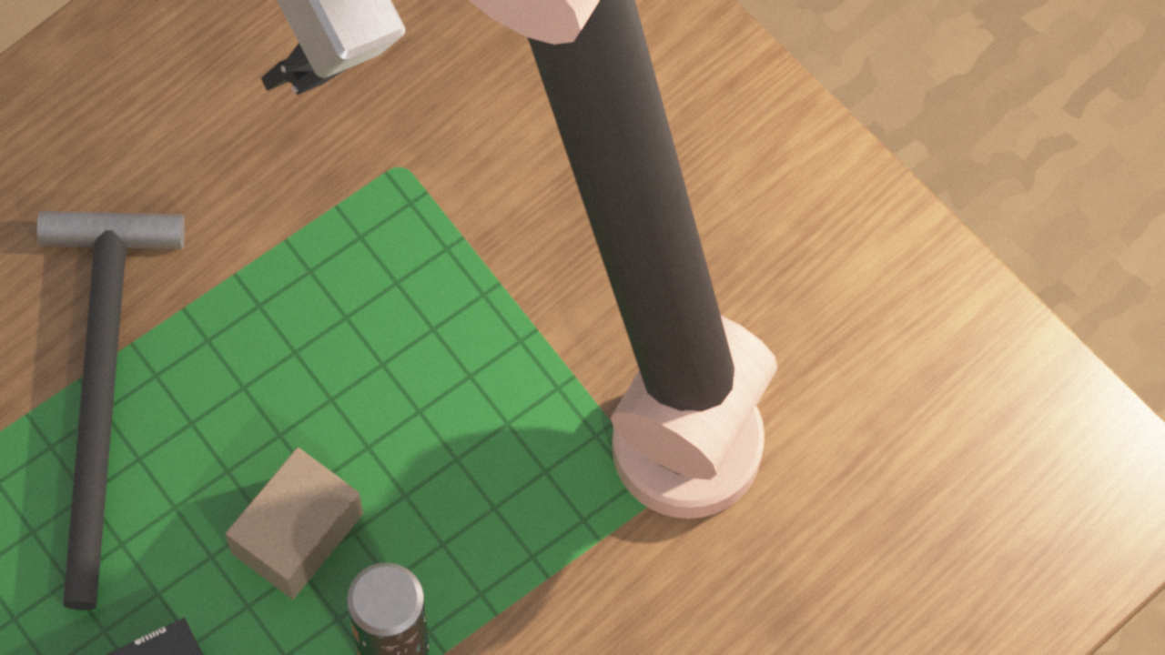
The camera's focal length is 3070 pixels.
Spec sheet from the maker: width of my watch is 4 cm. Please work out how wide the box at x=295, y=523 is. 9 cm.
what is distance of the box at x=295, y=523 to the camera 225 cm.
